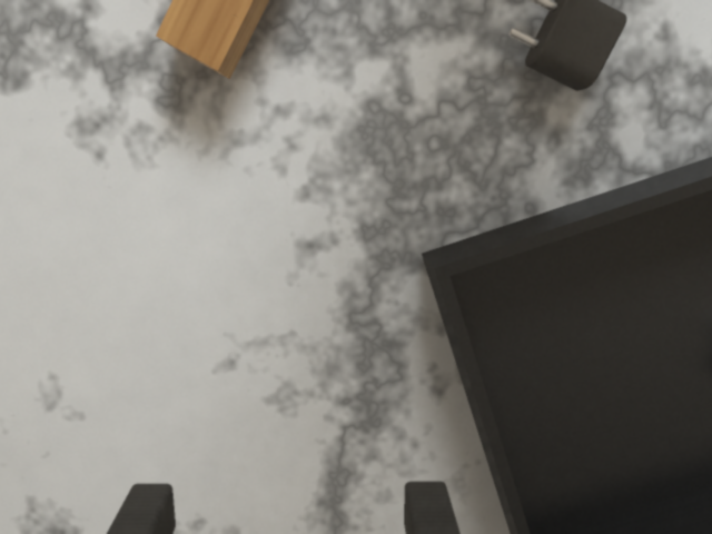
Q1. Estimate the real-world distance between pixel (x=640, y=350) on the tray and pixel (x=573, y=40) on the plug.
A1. ~17.4 cm

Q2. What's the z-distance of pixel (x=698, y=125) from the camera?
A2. ~33.6 cm

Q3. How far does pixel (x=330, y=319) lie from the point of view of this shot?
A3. ~34.8 cm

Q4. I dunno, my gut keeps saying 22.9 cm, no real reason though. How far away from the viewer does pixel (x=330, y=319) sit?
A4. ~34.8 cm

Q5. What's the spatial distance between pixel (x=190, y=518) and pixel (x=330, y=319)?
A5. ~14.9 cm

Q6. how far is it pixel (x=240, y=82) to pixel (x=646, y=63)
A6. ~21.2 cm

